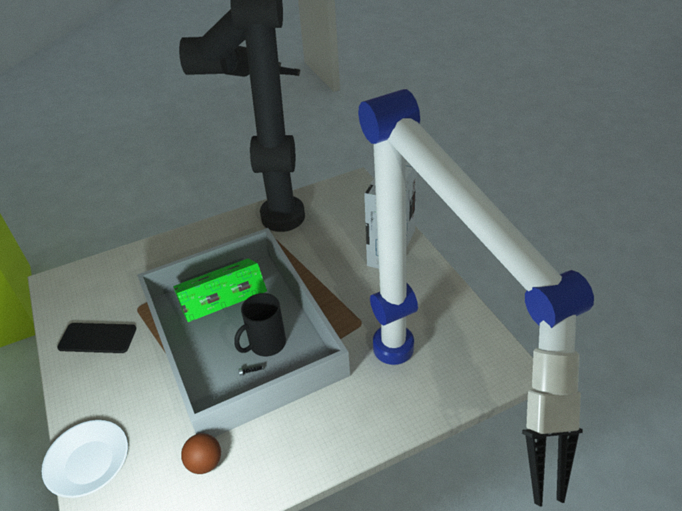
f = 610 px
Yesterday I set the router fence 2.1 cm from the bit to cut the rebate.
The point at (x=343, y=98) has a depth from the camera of 325.7 cm.
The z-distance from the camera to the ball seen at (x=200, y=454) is 100.5 cm.
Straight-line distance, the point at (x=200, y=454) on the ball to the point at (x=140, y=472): 13.3 cm.
